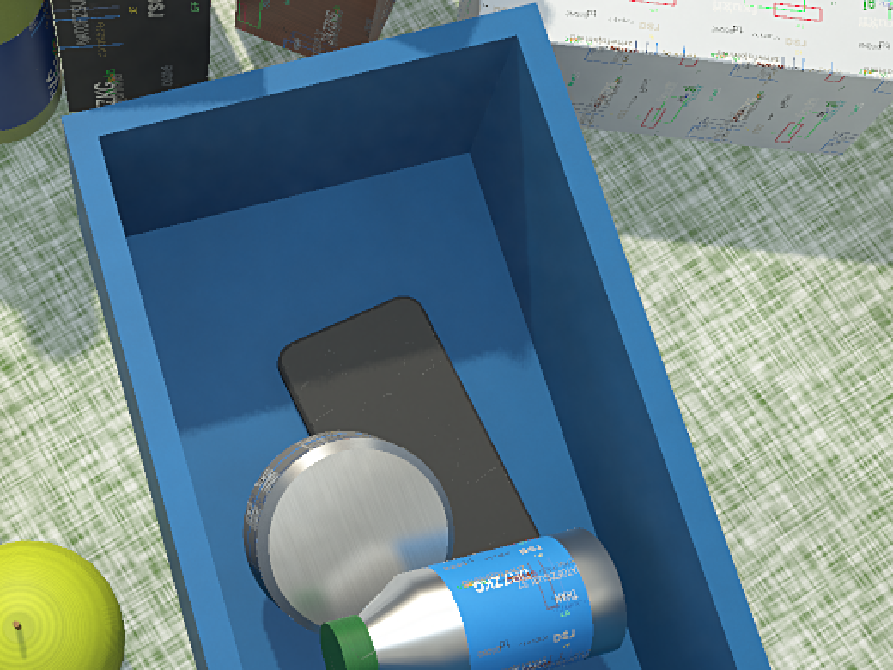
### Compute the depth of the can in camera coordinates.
67.8 cm

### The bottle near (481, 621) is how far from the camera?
63.9 cm

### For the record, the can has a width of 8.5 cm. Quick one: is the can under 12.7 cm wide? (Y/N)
Y

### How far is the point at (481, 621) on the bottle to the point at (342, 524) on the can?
7.3 cm

